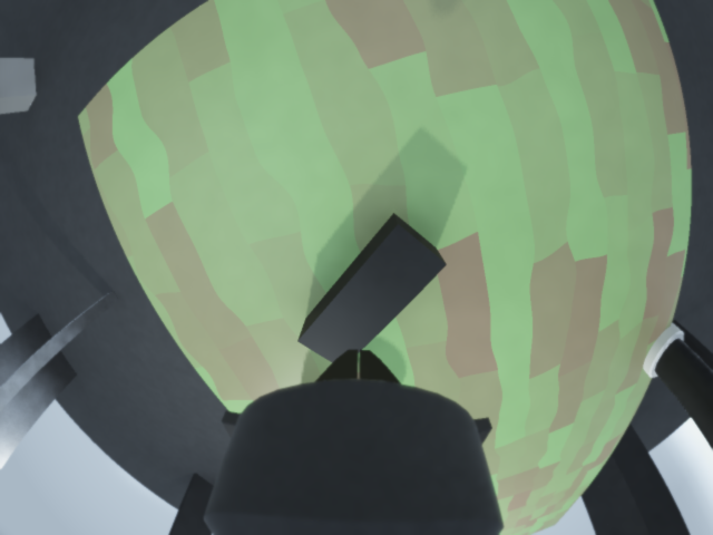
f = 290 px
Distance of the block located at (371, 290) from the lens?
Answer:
approx. 192 mm
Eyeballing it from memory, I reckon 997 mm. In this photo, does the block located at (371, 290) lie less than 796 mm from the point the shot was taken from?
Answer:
yes
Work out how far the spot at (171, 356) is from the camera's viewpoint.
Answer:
approx. 1231 mm
